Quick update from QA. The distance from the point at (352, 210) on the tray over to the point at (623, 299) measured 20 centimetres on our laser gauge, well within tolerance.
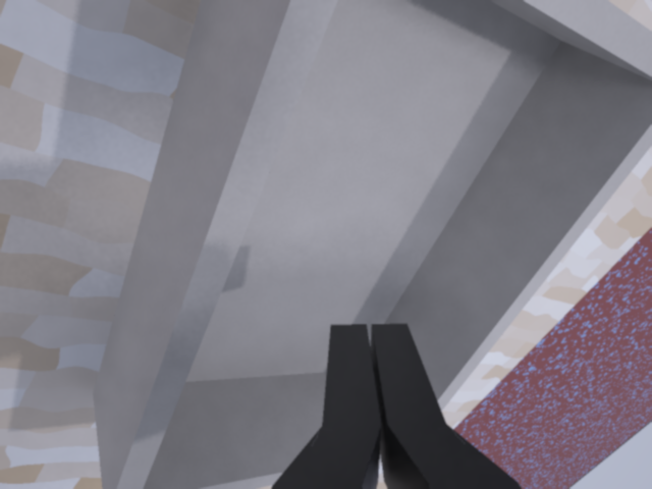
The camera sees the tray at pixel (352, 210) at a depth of 14 centimetres.
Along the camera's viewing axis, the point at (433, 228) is 16 centimetres out.
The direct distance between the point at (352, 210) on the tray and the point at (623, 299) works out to 20 centimetres.
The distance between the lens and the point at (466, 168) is 15 centimetres.
